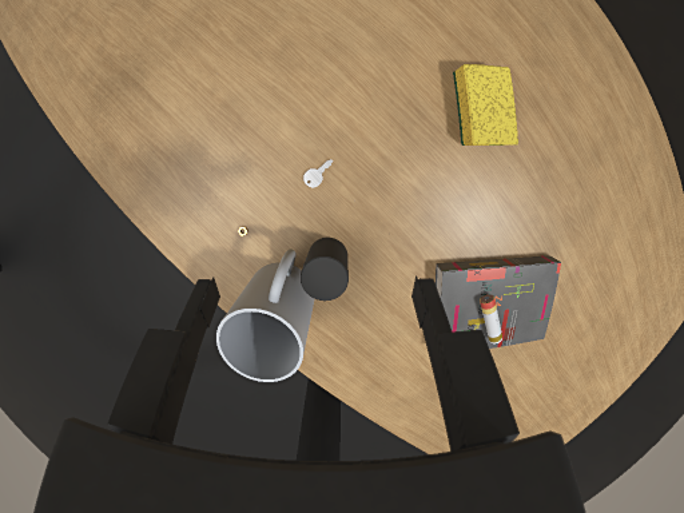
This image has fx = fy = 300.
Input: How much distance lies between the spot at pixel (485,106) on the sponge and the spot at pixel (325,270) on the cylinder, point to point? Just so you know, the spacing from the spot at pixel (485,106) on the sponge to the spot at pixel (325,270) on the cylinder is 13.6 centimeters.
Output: Between the spot at pixel (485,106) on the sponge and the spot at pixel (325,270) on the cylinder, the distance is 13.6 centimeters.
